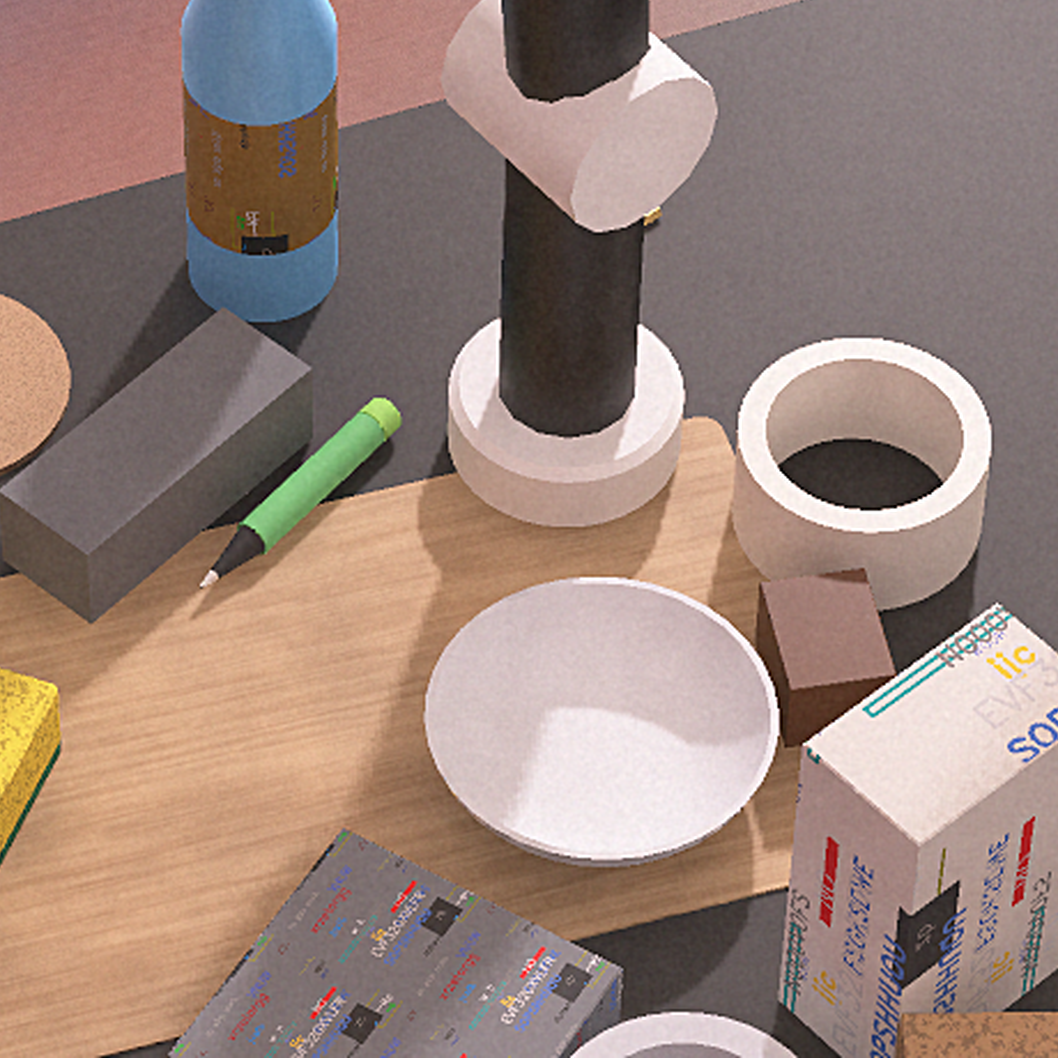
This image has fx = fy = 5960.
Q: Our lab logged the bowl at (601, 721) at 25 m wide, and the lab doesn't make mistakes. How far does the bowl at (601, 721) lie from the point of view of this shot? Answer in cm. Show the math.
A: 25 m can't be right, so I'll go by the picture.
True span ≈ 13.0 cm
Opposite edges: (426, 722), (776, 722)
Span in the image = 776 - 426 = 350 px
Distance = focal length · true span / span in the image = 5960 · 13.0 / 350 = 221.4 cm
